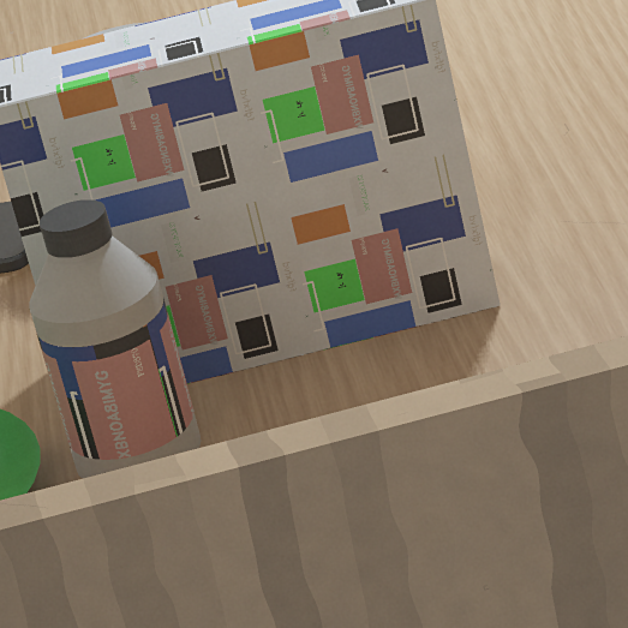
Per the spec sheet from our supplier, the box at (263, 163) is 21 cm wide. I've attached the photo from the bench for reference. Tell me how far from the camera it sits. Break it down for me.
True size = 21.0 cm (as stated)
Endpoints: (22, 239), (462, 129)
Size in pixels = √((462 - 22)² + (239 - 129)²) = 454 px
Focal length ≈ 2930 px
Distance from the camera = focal length × true size / size in pixels = 2930 × 21.0 / 454 = 135.5 cm
